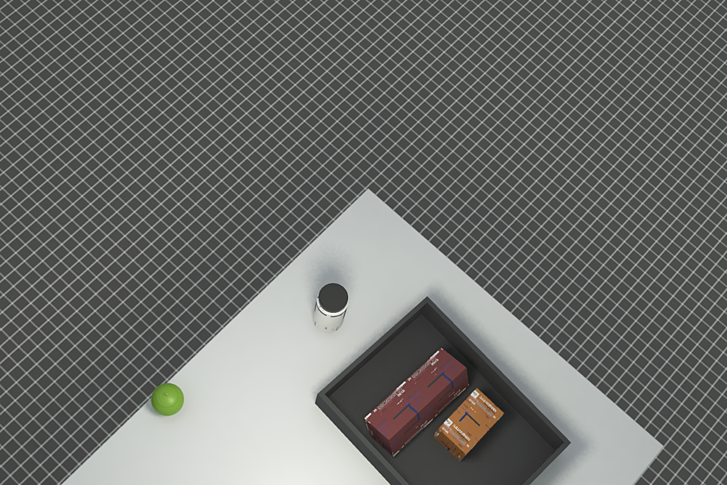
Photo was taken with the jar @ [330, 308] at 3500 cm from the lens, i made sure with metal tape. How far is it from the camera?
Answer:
Roughly 219 cm. The 3500 cm figure must have the wrong number or unit.
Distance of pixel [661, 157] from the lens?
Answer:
Somewhere near 342 cm.
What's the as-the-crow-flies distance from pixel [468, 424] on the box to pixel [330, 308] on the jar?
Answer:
Just about 35 cm.
